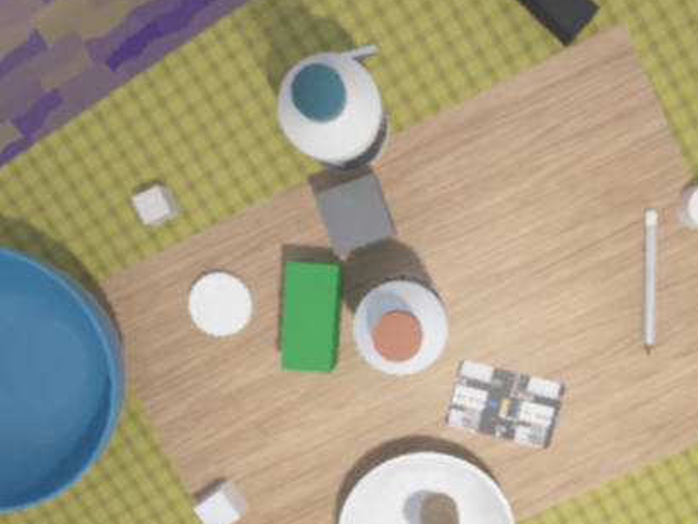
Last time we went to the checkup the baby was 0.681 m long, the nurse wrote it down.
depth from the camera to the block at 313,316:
0.458 m
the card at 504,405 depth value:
0.48 m
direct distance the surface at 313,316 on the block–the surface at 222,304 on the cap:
0.08 m
